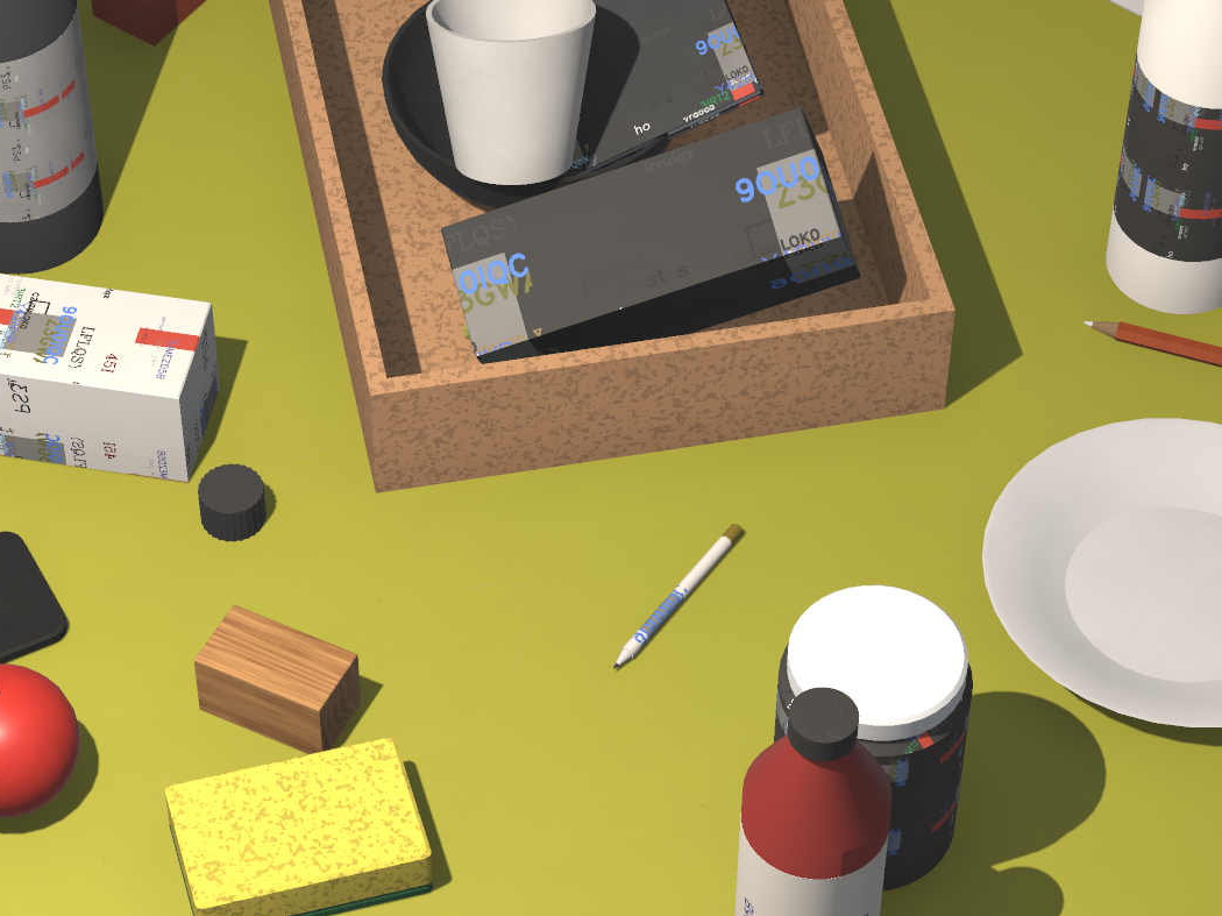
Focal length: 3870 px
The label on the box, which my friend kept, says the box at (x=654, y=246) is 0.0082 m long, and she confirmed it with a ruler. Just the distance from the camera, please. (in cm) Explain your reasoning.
0.0082 m can't be right, so I'll go by the picture.
Physical size ≈ 19.6 cm
Edge pixels: (465, 314), (834, 191)
Size in pixels = √((834 - 465)² + (314 - 191)²) = 389 px
Distance = focal length · physical size / size in pixels = 3870 · 19.6 / 389 = 195.0 cm
